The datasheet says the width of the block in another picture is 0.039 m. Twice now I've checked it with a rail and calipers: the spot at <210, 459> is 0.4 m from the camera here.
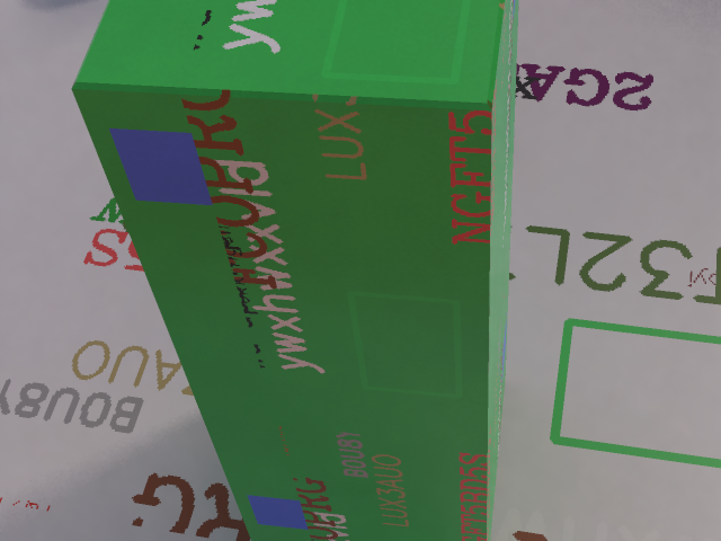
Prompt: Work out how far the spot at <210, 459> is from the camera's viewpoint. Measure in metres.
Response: 0.4 m

